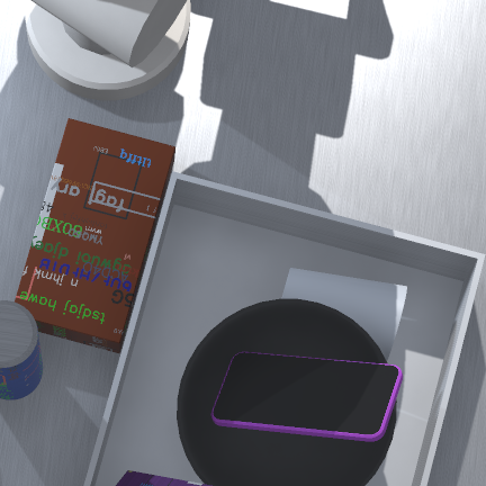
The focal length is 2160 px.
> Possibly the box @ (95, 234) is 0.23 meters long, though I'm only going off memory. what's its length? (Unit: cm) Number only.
18
